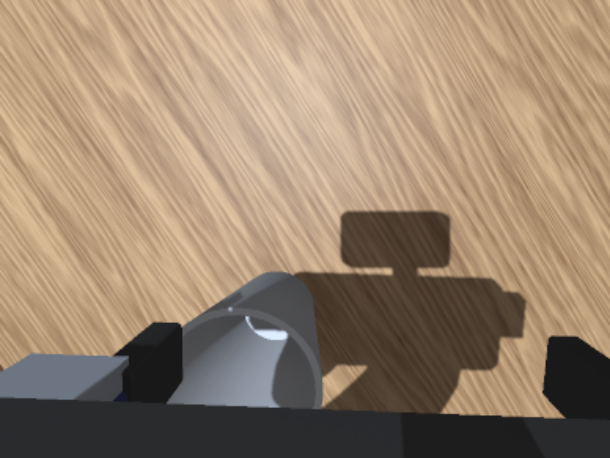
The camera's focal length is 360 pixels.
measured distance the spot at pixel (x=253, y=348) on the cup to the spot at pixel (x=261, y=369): 0.017 m
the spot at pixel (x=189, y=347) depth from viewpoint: 0.169 m
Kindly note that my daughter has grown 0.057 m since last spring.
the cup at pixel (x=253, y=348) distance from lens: 0.225 m
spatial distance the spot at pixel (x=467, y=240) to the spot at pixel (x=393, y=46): 0.126 m
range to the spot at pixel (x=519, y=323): 0.226 m
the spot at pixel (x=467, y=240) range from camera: 0.221 m
